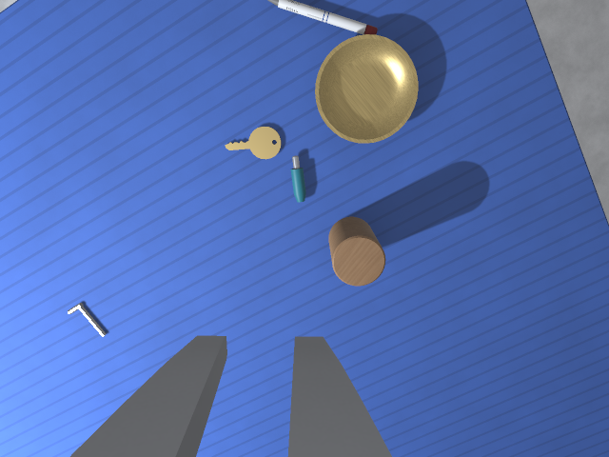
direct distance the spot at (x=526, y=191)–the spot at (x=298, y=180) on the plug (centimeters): 20.4
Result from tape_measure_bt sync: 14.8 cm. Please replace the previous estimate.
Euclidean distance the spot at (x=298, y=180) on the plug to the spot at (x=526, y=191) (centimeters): 14.8
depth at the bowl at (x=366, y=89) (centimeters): 23
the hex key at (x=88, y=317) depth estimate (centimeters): 27.4
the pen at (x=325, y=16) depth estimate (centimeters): 21.8
